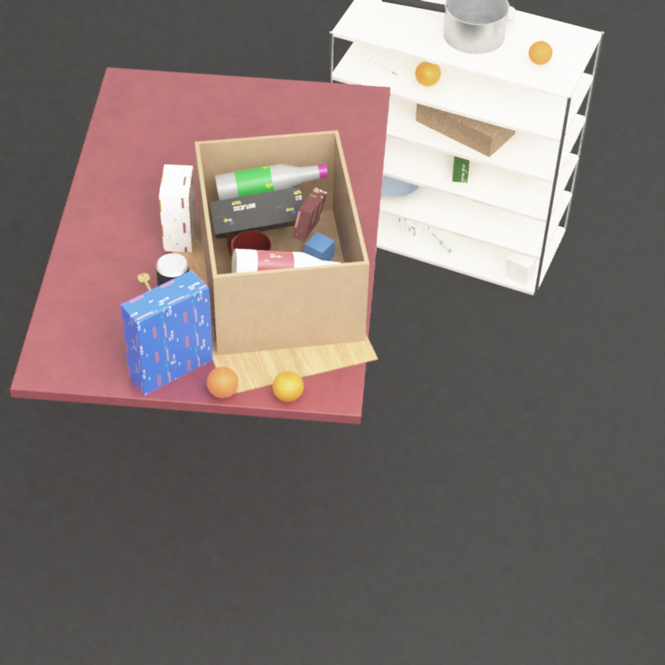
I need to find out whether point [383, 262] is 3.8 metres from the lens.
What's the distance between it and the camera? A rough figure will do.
Somewhere near 4.5 metres.
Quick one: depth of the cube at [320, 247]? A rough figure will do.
I'd say 3.2 metres.
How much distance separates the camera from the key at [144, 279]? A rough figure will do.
Roughly 3.2 metres.
